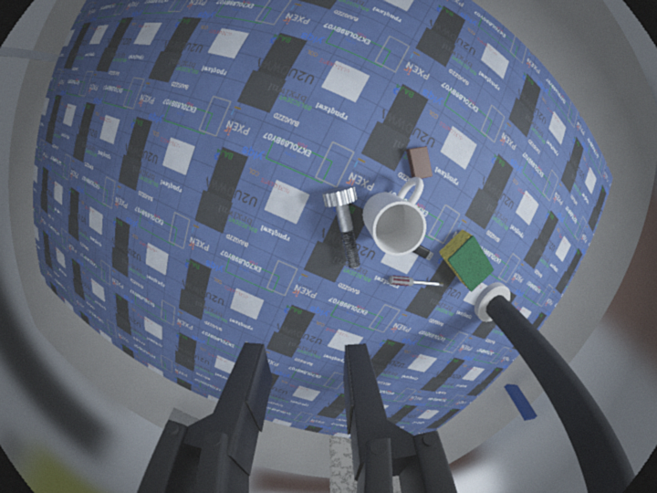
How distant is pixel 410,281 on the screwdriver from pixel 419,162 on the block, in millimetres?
196 mm

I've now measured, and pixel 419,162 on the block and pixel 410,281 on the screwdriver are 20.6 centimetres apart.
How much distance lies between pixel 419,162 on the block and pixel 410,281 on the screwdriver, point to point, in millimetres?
206 mm

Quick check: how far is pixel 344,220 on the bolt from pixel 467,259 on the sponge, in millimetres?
229 mm

